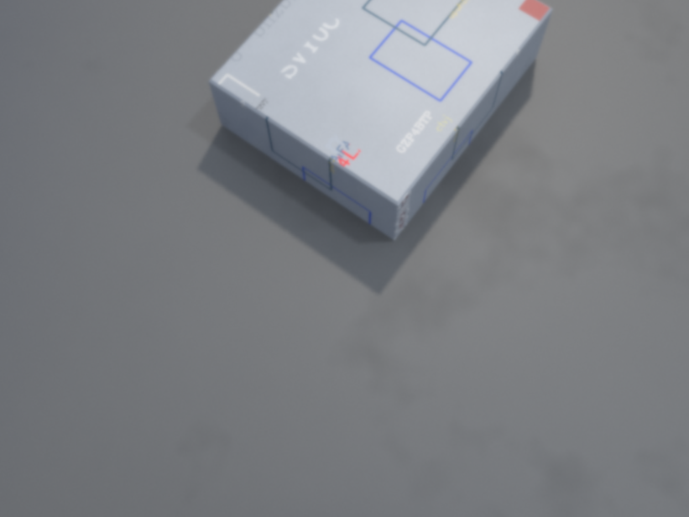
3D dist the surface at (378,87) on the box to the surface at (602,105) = 3.3 in
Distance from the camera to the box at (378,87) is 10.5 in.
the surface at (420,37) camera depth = 10.8 in
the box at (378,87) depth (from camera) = 10.5 in
